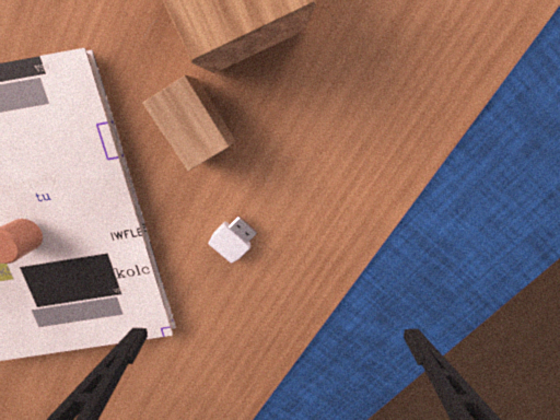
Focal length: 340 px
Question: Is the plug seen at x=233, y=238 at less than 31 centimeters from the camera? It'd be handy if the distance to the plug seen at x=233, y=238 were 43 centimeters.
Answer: Yes

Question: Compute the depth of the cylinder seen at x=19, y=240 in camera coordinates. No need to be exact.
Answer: Estimated at 20 centimeters.

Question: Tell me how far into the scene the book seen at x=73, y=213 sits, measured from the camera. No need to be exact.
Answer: 22 centimeters, roughly.

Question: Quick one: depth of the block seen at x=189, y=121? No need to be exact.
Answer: Estimated at 18 centimeters.

